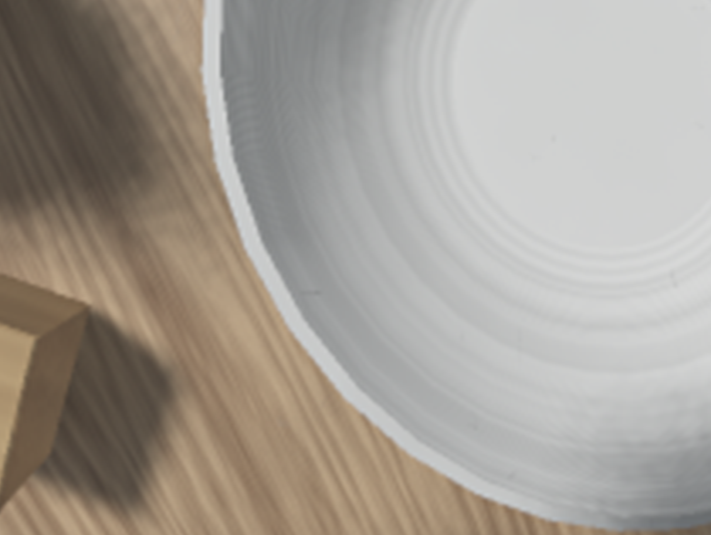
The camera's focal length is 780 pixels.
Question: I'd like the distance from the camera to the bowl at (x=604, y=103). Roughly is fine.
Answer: It's 7 inches away.

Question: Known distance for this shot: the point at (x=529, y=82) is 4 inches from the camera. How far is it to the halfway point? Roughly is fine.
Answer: That would be 2 inches.

